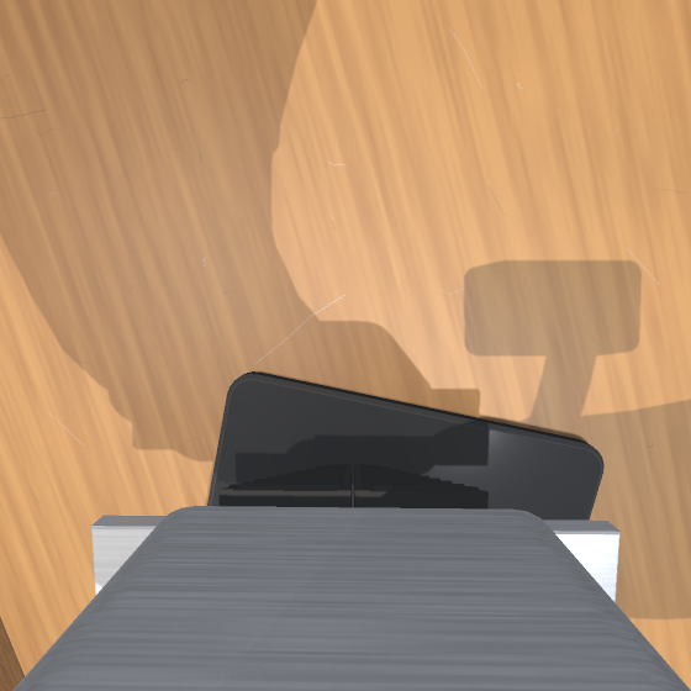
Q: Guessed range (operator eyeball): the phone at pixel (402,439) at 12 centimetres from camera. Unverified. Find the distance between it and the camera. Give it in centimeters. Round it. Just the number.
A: 16
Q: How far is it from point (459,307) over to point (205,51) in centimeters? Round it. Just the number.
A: 13
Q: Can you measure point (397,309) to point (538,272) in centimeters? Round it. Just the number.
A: 5
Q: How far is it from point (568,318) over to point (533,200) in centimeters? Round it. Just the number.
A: 5
